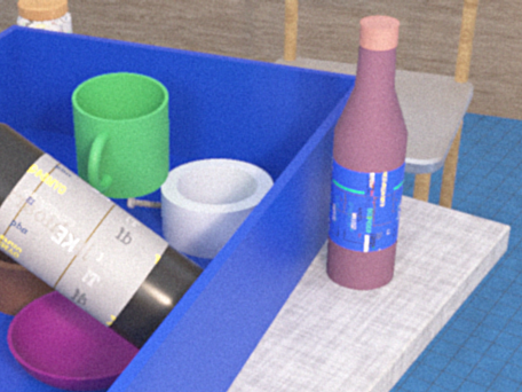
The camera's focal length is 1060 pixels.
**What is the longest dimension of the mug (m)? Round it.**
Around 0.12 meters

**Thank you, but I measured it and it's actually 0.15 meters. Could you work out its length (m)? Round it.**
0.15 meters

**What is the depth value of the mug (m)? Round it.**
Around 1.2 meters

